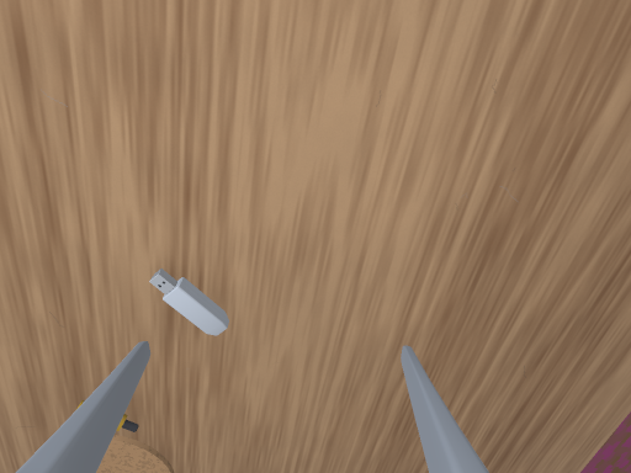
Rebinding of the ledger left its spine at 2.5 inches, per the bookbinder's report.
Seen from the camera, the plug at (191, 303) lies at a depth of 8.4 inches.
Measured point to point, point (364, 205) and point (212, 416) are 7.7 inches apart.
